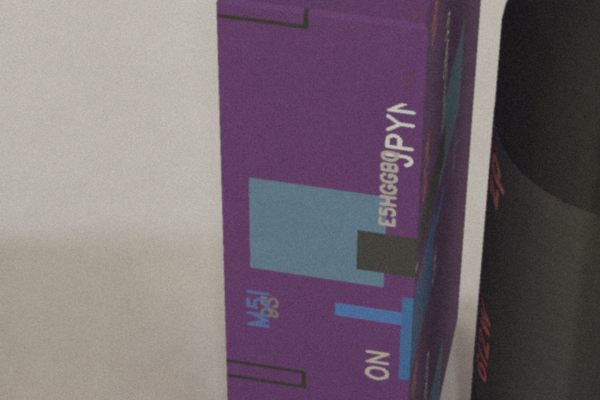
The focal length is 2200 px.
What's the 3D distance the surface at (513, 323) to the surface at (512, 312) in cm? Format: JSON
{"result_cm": 0.3}
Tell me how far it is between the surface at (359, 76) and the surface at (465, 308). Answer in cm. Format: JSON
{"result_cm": 17.6}
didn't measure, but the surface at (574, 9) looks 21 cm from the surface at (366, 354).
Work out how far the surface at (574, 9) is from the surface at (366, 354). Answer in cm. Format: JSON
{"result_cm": 8.8}
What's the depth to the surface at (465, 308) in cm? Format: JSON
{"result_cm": 56.7}
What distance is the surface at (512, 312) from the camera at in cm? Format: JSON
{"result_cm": 45.7}
